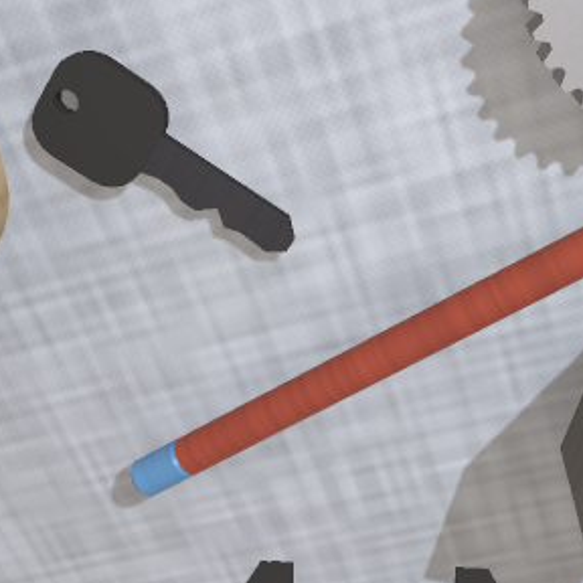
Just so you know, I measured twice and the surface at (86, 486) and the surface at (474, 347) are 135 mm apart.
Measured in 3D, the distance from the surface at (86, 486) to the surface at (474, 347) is 135 mm.
